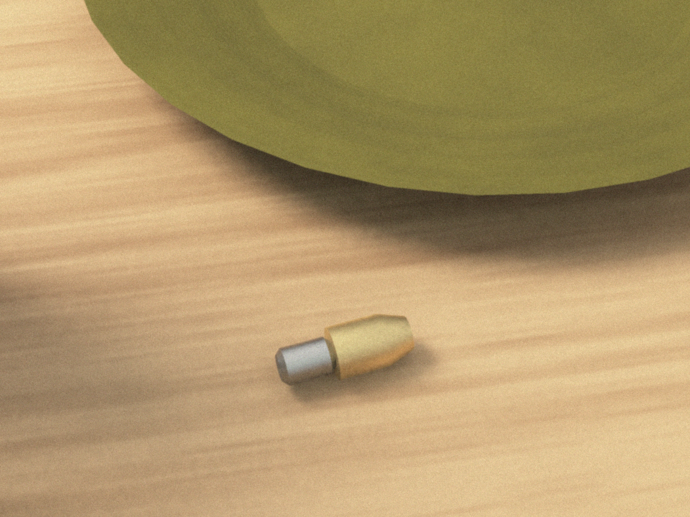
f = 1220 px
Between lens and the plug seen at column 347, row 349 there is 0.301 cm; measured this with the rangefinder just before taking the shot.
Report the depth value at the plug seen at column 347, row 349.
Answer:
I think there's been a mix-up: it looks like 0.301 meters, not 0.301 cm.
